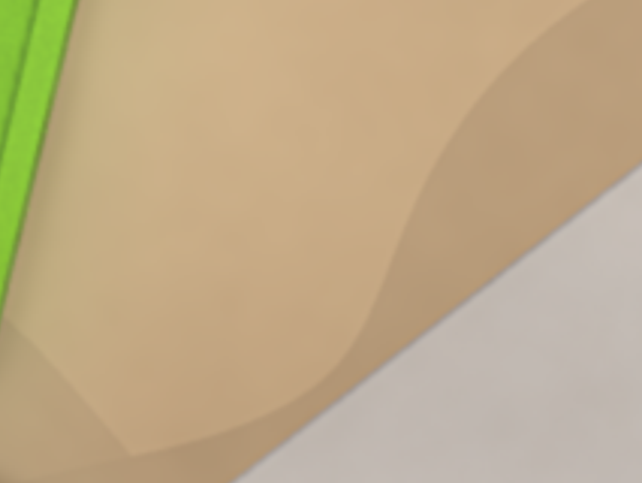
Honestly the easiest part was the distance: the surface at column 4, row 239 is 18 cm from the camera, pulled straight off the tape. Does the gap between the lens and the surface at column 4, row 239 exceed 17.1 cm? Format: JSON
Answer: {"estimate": true}
